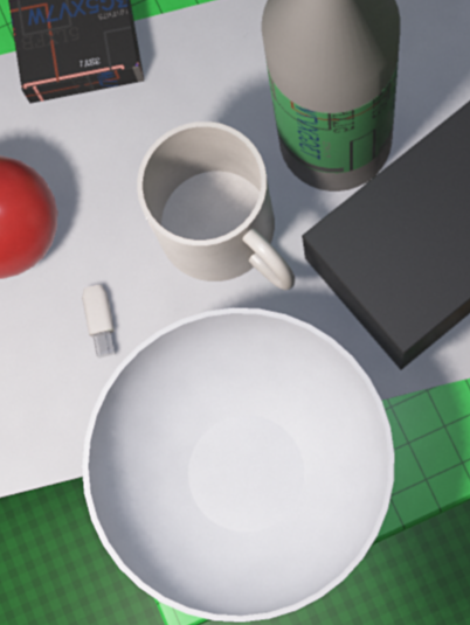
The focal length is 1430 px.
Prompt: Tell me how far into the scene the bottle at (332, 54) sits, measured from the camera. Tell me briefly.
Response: Somewhere near 29.3 inches.

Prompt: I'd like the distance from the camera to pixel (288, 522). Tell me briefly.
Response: Somewhere near 35.3 inches.

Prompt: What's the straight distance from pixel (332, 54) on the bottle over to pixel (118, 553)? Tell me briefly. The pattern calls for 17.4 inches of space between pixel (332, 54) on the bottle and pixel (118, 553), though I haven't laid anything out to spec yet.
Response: 12.4 inches

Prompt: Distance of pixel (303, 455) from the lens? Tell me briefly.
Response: Approximately 35.7 inches.

